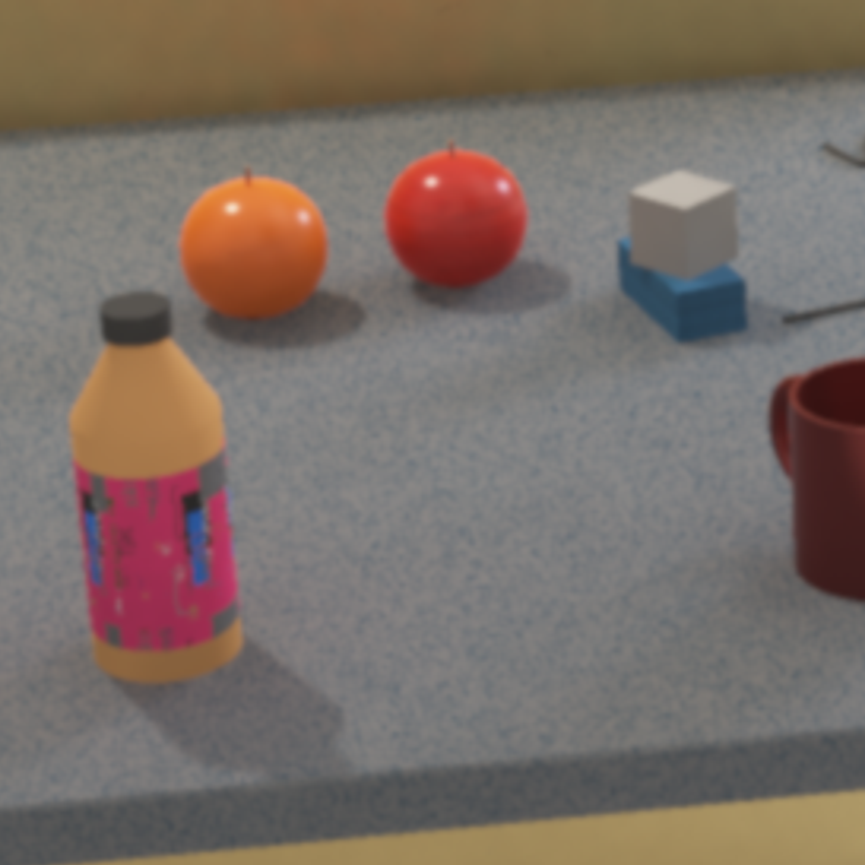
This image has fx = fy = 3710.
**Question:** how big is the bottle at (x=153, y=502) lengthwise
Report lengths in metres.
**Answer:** ~0.17 metres

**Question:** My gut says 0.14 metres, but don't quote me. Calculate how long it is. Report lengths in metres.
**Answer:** ~0.17 metres

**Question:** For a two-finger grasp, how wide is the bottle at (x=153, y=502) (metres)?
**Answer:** ~0.06 metres

